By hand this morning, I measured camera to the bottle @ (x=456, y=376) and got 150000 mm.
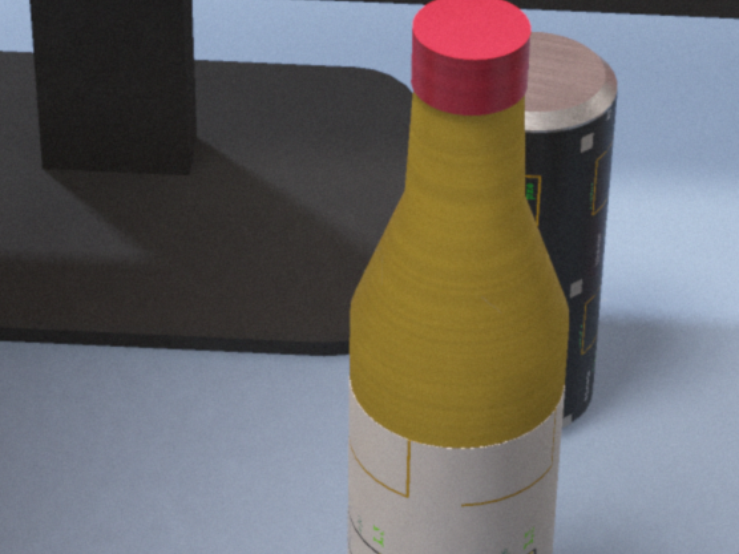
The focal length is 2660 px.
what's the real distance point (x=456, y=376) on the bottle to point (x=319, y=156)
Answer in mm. 310 mm
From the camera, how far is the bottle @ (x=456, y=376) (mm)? About 702 mm, going by the photo. Is 150000 mm a typo?
